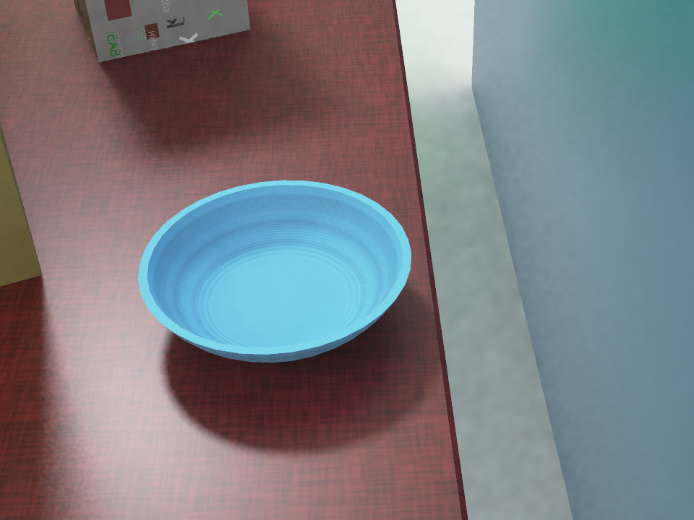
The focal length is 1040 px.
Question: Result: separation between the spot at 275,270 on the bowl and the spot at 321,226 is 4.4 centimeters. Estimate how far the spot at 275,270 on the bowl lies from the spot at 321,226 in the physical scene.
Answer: 4.4 centimeters

